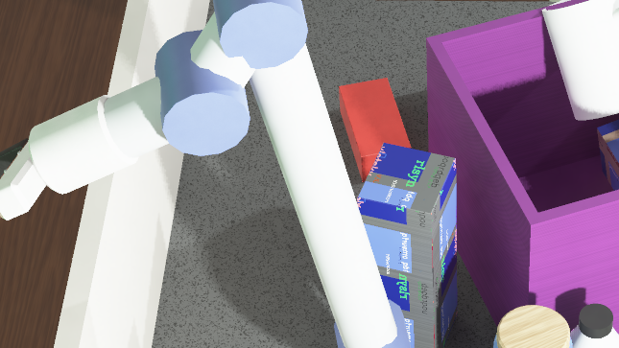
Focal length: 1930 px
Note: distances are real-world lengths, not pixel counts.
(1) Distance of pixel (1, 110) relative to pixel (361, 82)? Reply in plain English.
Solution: Somewhere around 1.34m.
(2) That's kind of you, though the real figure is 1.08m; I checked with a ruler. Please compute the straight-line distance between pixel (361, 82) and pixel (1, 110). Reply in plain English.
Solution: It comes to 1.08m.
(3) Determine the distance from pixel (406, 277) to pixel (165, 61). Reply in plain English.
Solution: 0.33m
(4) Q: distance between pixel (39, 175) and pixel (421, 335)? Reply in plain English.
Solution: 0.39m
